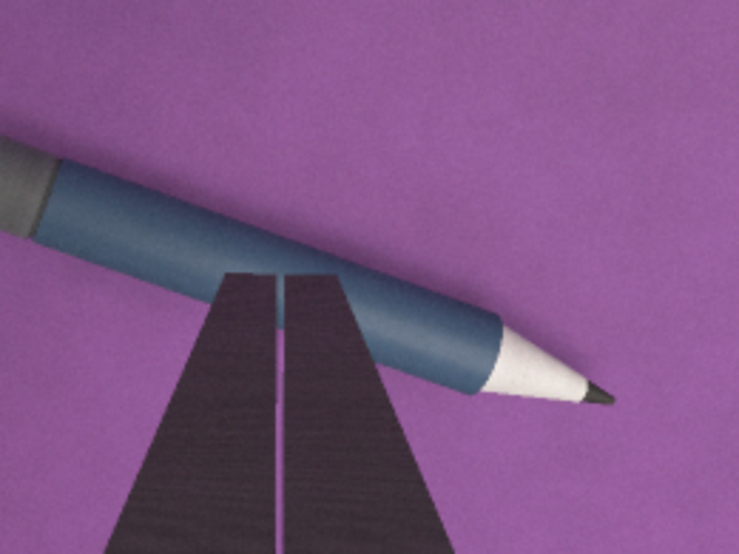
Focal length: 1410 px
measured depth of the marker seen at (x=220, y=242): 22.3 centimeters
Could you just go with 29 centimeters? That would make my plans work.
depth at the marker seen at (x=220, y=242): 22.3 centimeters
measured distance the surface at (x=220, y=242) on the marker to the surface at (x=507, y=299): 5.3 centimeters
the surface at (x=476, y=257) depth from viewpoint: 24.1 centimeters
